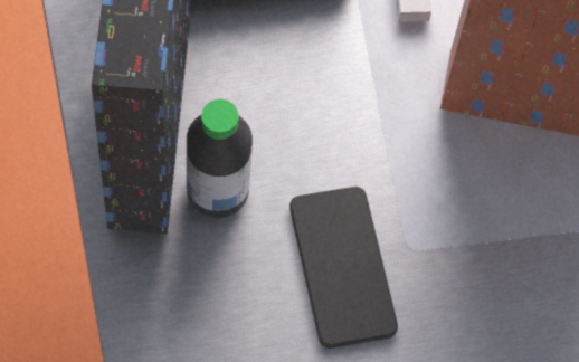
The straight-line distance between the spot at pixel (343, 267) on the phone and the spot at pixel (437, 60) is 0.2 metres.
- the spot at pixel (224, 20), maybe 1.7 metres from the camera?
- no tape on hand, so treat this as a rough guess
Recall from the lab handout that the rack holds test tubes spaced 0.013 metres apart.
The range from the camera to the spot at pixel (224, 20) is 1.6 metres.
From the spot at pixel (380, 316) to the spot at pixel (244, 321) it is 0.1 metres.
